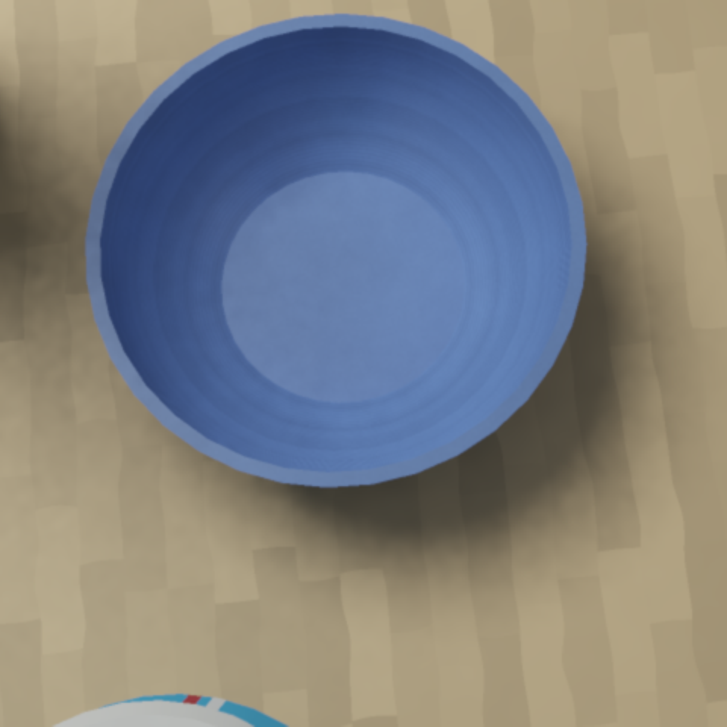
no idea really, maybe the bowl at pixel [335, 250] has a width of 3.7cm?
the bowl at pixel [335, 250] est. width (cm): 10.2
